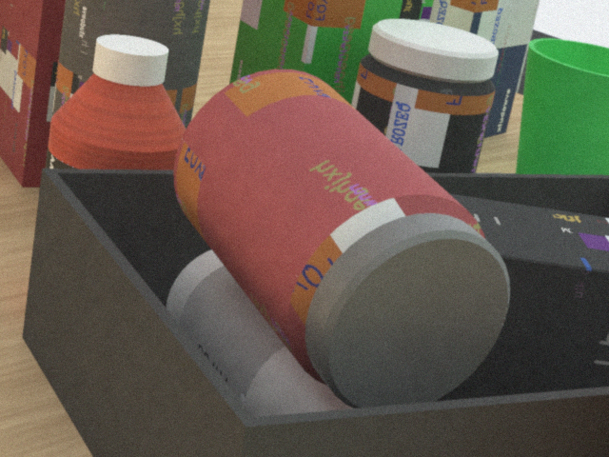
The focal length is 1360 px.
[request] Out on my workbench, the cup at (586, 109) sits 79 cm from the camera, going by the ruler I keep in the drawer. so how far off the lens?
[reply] 79 cm
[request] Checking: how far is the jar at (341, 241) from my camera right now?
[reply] roughly 42.1 cm
